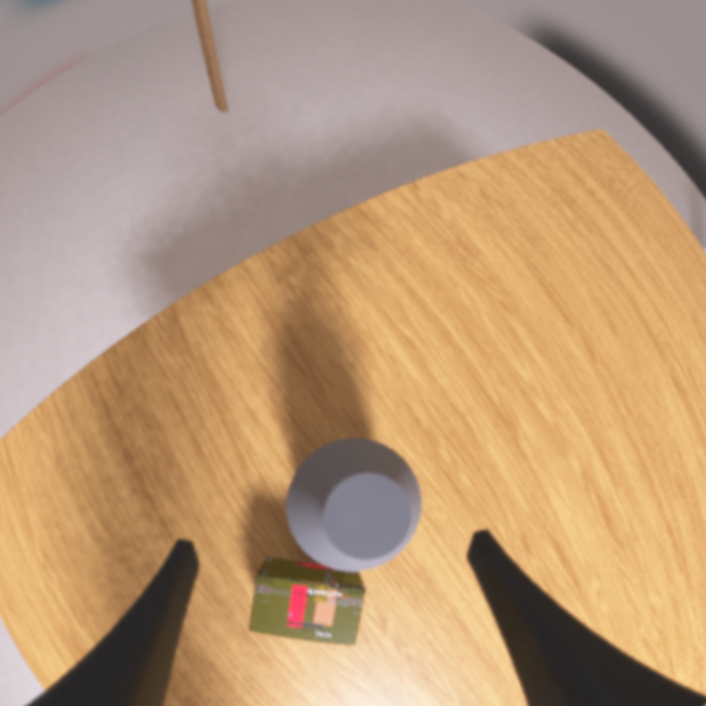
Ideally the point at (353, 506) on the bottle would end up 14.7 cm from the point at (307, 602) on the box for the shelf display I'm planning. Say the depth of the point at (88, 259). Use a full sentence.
Measured from the camera, the point at (88, 259) is 124.8 cm away.
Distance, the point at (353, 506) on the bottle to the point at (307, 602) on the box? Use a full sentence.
From the point at (353, 506) on the bottle to the point at (307, 602) on the box it is 11.1 cm.
